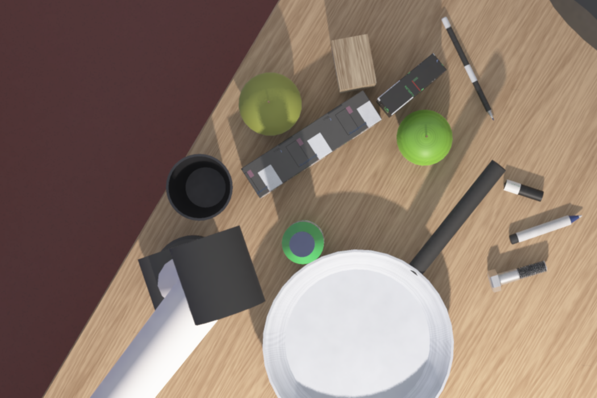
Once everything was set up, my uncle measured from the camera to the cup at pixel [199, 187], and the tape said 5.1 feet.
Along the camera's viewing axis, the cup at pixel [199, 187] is 5.1 feet out.
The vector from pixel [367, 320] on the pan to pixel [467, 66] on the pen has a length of 1 foot.
